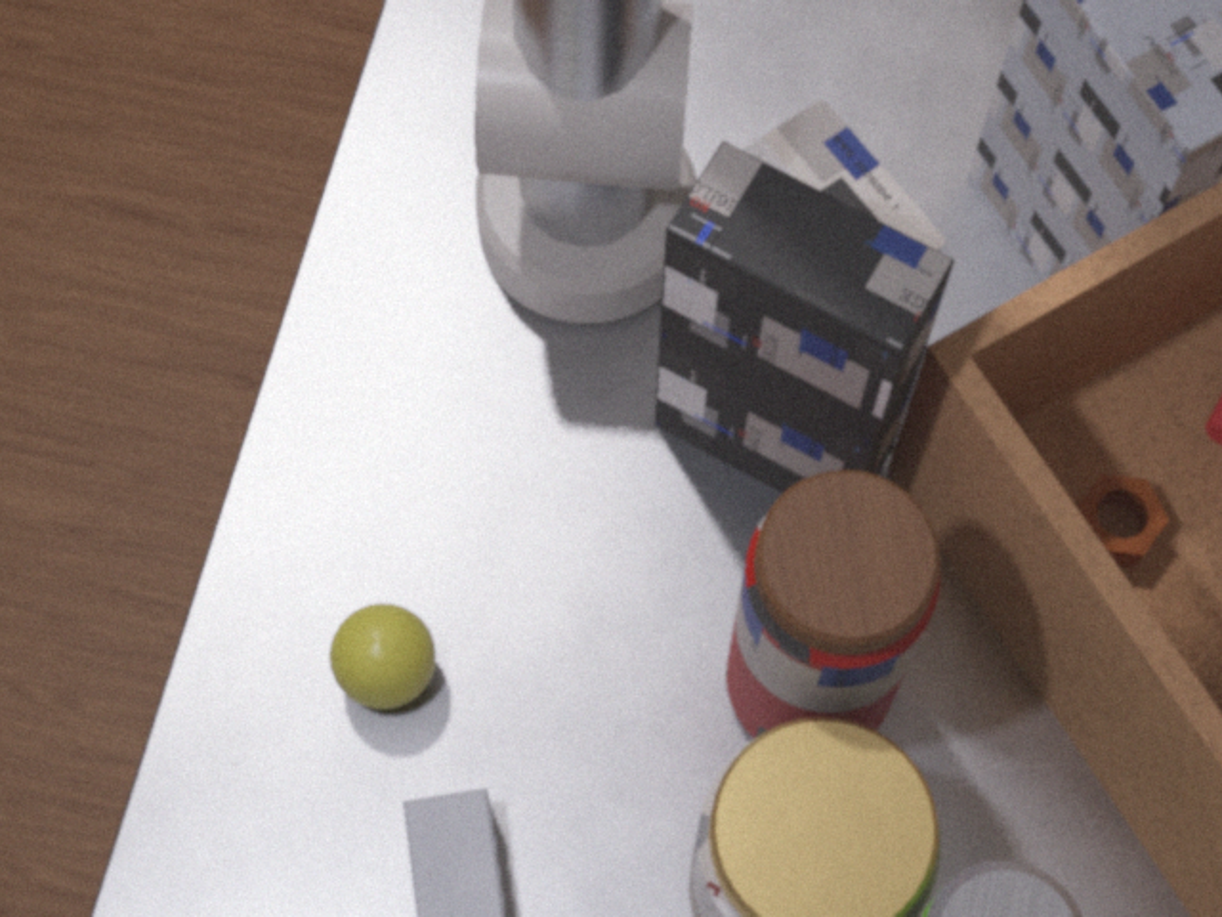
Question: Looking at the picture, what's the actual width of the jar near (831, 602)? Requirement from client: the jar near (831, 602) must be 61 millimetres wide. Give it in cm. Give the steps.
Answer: Distance from the camera ≈ 73.5 cm
Edge pixels: (739, 591), (927, 626)
Size in pixels = √((927 − 739)² + (626 − 591)²) = 191 px
Focal length ≈ 2220 px
Real size = distance from the camera × size in pixels / focal length = 73.5 × 191 / 2220 = 6.3 cm
